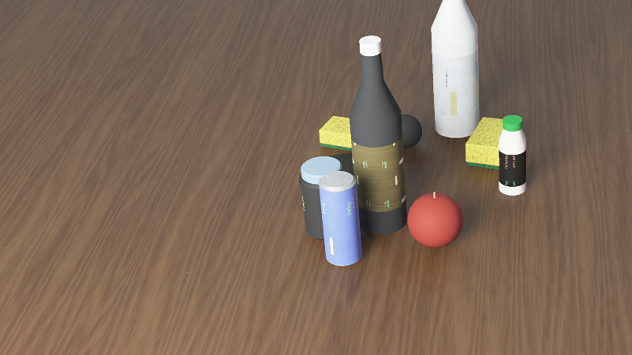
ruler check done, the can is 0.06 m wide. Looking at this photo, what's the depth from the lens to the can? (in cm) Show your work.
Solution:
True size ≈ 6.0 cm (given)
Edge pixels: (322, 220), (358, 217)
Size in the image = sqrt((358 - 322)^2 + (220 - 217)^2) = 36 px
Focal length ≈ 1230 px
Depth = focal length * true size / size in the image = 1230 * 6.0 / 36 = 205.0 cm
